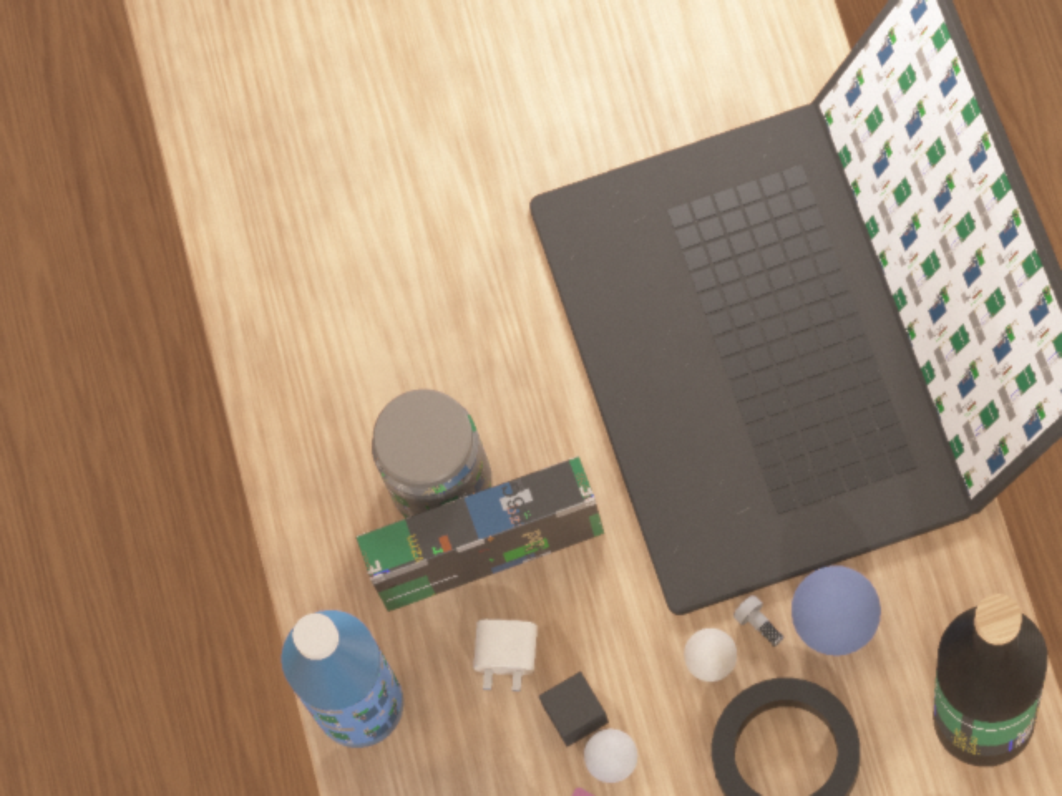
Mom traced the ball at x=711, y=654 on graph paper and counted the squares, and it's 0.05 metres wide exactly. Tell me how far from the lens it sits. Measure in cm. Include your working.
True size = 5.0 cm, as given
Endpoints: (684, 655), (735, 655)
Size in the image = 735 − 684 = 51 px
Focal length ≈ 3350 px
Distance from the camera = focal length × true size ÷ size in the image = 3350 × 5.0 ÷ 51 = 328.4 cm
